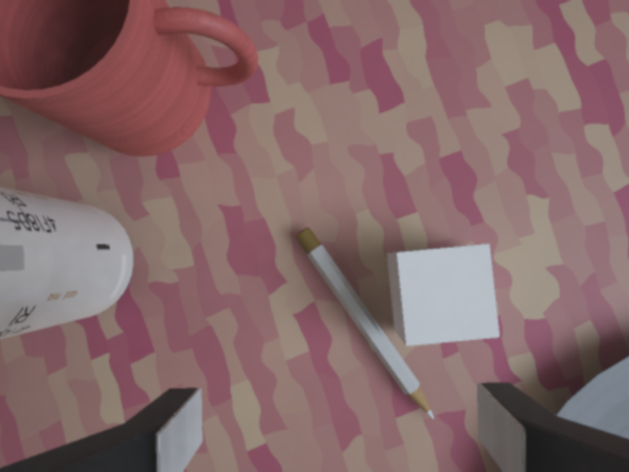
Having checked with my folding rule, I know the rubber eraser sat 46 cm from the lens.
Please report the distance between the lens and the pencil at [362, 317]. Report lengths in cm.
26.4 centimeters
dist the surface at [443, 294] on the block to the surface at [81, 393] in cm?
21.4 centimeters
